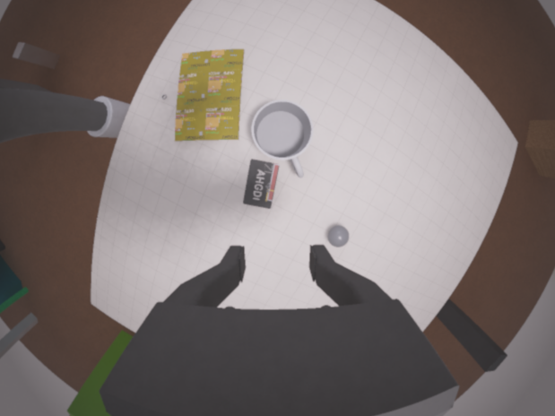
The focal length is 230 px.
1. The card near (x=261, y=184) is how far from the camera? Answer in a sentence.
The camera sees the card near (x=261, y=184) at a depth of 412 mm.
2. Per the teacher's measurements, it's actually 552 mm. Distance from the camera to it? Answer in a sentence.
The camera is separated from the card near (x=261, y=184) by 552 mm.
